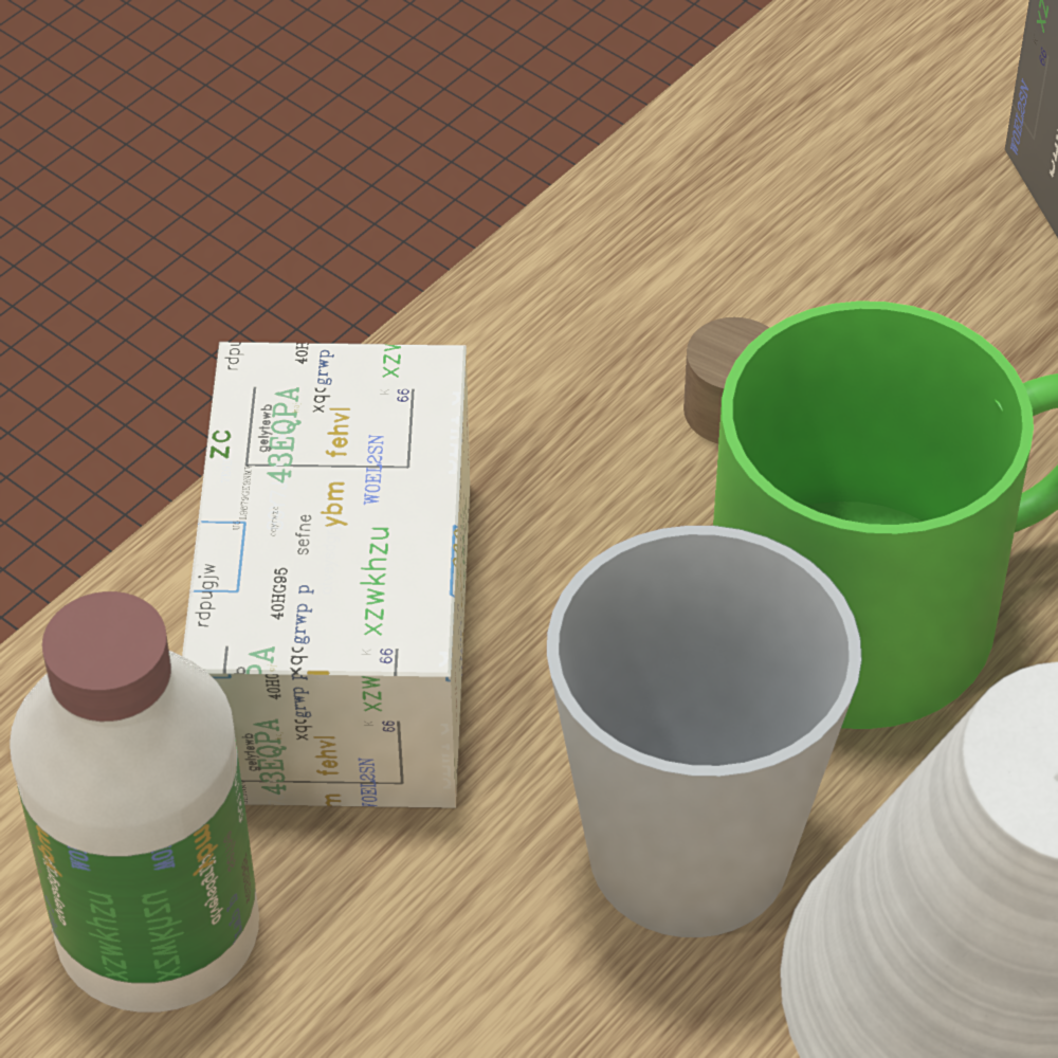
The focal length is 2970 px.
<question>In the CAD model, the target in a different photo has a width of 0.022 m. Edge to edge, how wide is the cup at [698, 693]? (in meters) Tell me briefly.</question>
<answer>Looks like 0.075 m.</answer>
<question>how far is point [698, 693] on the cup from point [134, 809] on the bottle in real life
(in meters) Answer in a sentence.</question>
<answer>It comes to 0.173 m.</answer>
